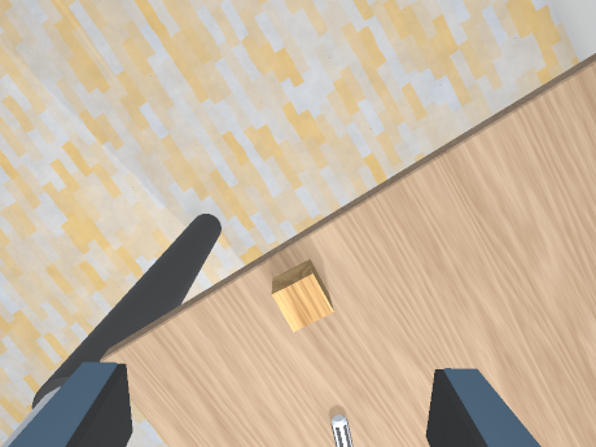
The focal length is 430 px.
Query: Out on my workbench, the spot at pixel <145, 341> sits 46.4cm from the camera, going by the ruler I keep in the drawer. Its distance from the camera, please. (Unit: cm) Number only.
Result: 46.4
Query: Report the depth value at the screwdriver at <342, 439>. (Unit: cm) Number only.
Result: 48
